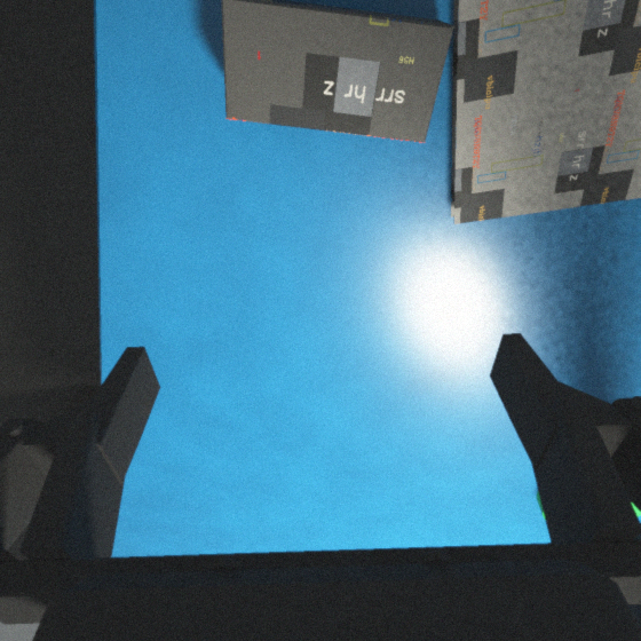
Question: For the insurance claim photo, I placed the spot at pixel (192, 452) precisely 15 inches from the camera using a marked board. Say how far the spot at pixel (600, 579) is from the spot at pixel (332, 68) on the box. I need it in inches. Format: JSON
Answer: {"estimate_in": 6.6}

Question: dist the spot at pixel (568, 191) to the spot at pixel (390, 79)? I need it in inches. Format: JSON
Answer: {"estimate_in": 4.3}

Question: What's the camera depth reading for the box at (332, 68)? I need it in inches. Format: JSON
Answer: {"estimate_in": 6.2}

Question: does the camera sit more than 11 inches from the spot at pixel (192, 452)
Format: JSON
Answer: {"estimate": true}

